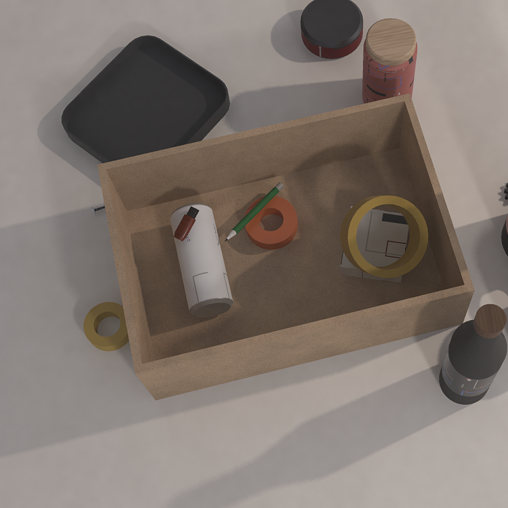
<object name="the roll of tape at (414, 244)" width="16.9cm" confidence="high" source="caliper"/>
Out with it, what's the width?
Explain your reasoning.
Physical size = 16.9 cm (from the question)
No estimate is needed, so the answer is 16.9 cm.
